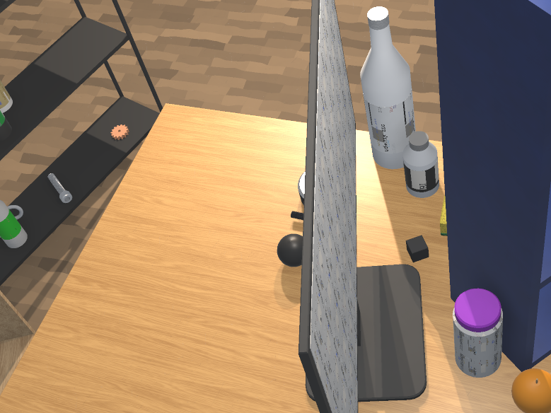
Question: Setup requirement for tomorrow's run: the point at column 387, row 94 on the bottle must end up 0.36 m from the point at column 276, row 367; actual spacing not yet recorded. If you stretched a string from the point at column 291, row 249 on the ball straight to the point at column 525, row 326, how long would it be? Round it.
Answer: 0.38 m

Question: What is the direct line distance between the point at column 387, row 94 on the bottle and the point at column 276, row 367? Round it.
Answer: 0.44 m

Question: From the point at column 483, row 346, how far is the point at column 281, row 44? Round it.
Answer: 1.7 m

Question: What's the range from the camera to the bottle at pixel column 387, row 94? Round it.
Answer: 1.28 m

